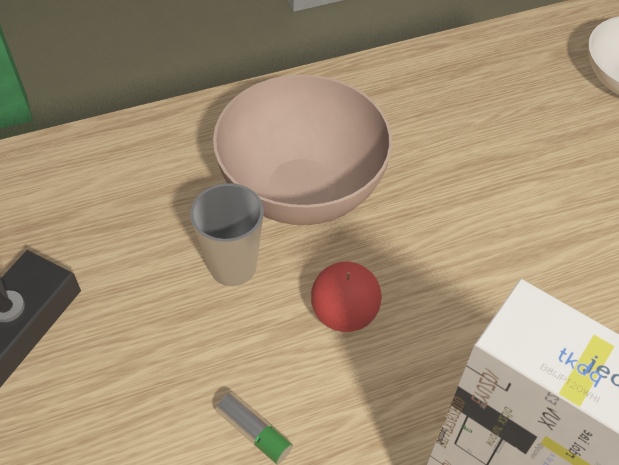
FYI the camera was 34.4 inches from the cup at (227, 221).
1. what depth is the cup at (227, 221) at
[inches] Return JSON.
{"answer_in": 34.4}
